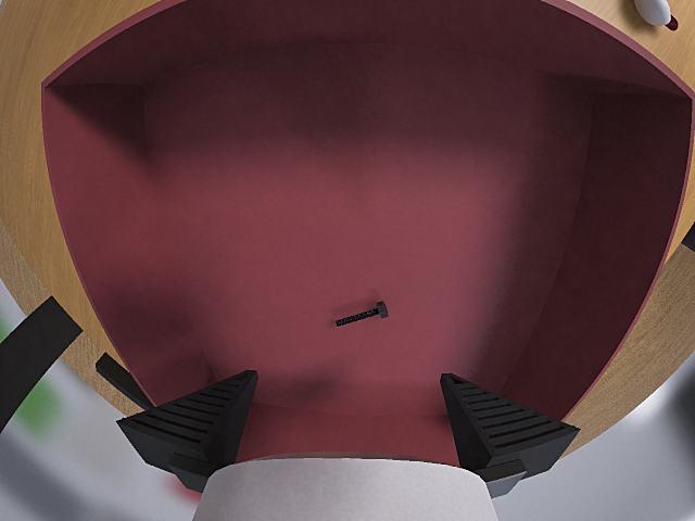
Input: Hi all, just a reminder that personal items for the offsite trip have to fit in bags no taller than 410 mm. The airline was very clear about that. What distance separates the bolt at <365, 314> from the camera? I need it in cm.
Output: The distance from the camera to the bolt at <365, 314> is 15.6 cm.
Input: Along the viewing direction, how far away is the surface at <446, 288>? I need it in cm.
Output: Seen from the camera, the surface at <446, 288> lies at a depth of 15 cm.
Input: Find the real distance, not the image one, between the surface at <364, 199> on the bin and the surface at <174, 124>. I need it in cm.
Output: The surface at <364, 199> on the bin and the surface at <174, 124> are 11.3 cm apart.
